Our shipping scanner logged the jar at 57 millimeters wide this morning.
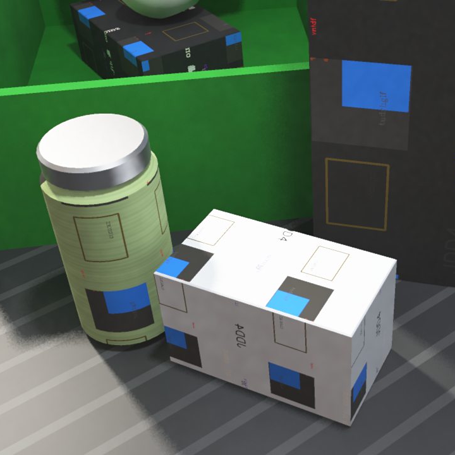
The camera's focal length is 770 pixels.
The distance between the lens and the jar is 380 millimeters.
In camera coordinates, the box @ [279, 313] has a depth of 364 millimeters.
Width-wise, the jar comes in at 57 millimeters.
